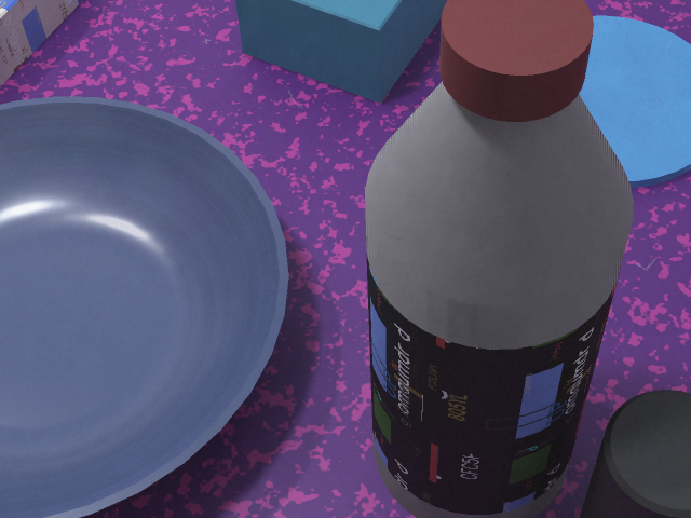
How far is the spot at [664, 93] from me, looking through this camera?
0.461 m
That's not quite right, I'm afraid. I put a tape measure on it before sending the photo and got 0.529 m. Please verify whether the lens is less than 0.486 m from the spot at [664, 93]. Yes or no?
no
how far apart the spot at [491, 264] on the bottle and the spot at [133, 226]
0.236 m
